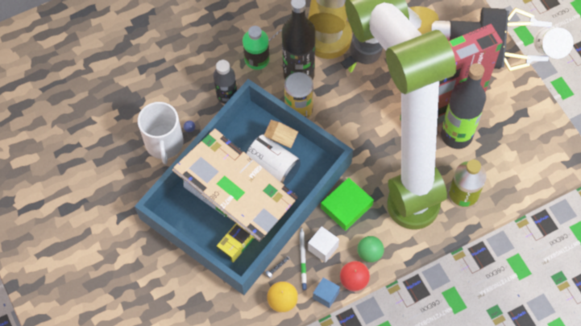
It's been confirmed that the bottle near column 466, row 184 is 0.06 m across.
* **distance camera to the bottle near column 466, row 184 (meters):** 2.06
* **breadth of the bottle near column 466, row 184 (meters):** 0.06
